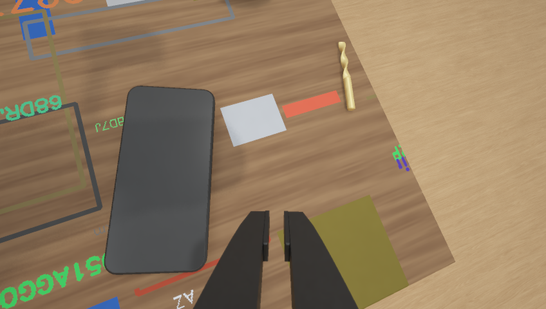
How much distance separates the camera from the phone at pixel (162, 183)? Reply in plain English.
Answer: Seen from the camera, the phone at pixel (162, 183) lies at a depth of 8.1 inches.
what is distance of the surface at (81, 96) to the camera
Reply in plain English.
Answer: The camera sees the surface at (81, 96) at a depth of 8.7 inches.
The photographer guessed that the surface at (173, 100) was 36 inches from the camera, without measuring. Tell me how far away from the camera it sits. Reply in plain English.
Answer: The scene depth at the surface at (173, 100) is 8.7 inches.
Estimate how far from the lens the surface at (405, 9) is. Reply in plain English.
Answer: The scene depth at the surface at (405, 9) is 54.9 inches.
